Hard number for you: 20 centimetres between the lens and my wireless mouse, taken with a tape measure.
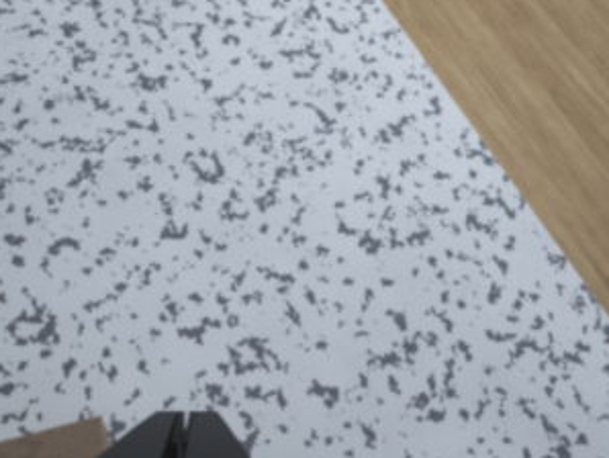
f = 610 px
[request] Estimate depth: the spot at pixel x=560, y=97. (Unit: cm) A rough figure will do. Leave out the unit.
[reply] 158
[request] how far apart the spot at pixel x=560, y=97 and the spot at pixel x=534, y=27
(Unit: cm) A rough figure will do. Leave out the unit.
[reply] 22
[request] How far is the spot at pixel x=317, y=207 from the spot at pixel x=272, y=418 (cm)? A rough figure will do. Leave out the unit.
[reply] 11
